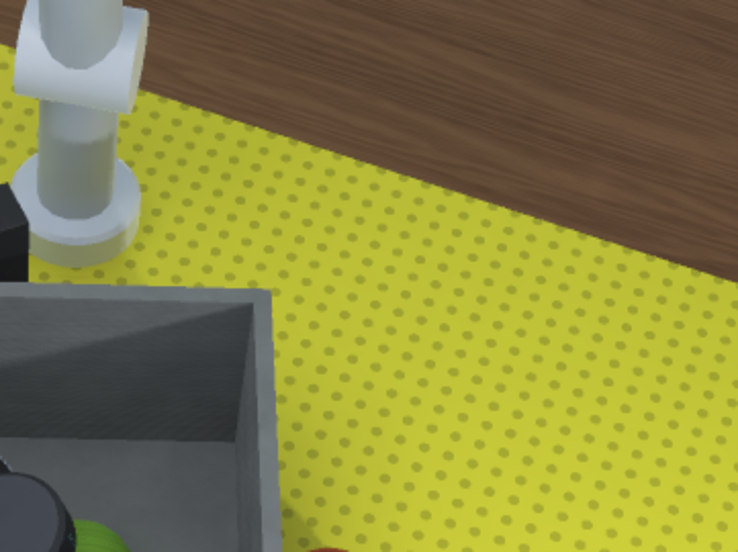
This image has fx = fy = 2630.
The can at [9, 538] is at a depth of 6 ft.
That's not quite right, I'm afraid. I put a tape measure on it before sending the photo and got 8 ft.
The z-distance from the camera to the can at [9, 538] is 8 ft.
